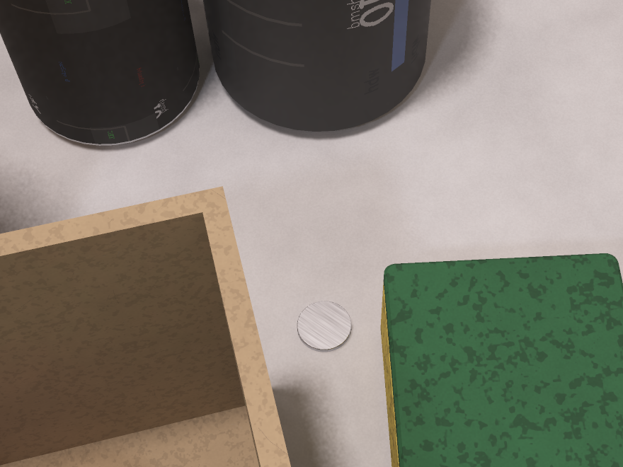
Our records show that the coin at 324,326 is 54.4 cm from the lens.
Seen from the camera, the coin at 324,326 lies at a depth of 54.4 cm.
